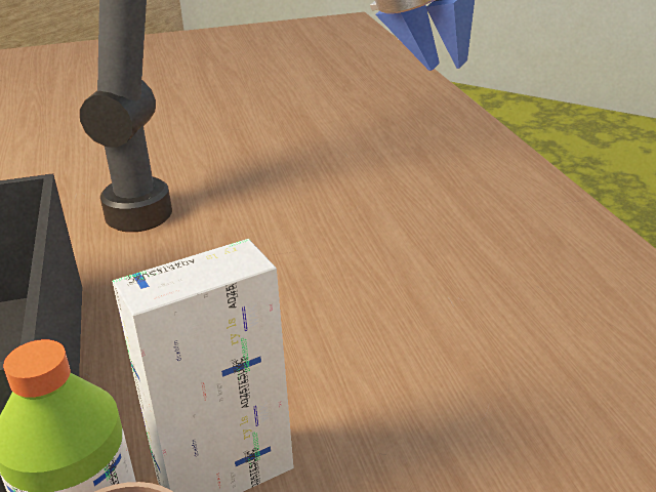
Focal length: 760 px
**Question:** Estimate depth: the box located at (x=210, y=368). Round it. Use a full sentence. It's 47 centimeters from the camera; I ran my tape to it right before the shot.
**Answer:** The camera is separated from the box located at (x=210, y=368) by 47 centimeters.

